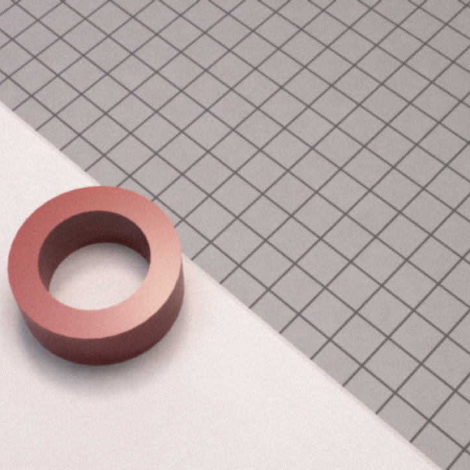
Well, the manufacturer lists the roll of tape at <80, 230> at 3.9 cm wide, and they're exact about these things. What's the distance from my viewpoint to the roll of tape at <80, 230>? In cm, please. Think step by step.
Real size = 3.9 cm (from the question)
Edge pixels: (18, 307), (179, 243)
Size in the image = √((179 − 18)² + (307 − 243)²) = 173 px
Focal length ≈ 990 px
Depth = focal length × real size ÷ size in the image = 990 × 3.9 ÷ 173 = 22.3 cm
